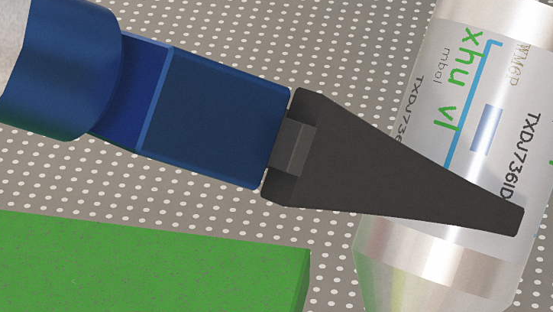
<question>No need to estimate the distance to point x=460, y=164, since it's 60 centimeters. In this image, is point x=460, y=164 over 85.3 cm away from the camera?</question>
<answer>no</answer>
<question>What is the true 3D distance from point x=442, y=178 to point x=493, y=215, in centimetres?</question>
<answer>Straight line: 3.1 cm.</answer>
